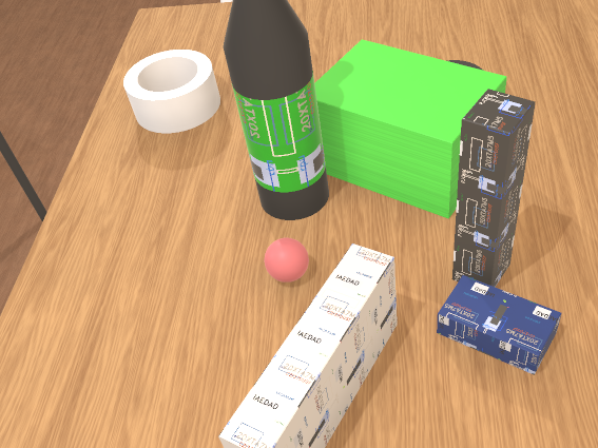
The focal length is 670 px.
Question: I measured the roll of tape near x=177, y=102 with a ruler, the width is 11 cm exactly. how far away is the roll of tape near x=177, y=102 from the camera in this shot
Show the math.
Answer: Actual span = 11.0 cm, as given
Opposite edges: (131, 105), (214, 77)
Span in the image = √((214 - 131)² + (105 - 77)²) = 88 px
Distance from the camera = focal length · actual span / span in the image = 670 · 11.0 / 88 = 83.8 cm
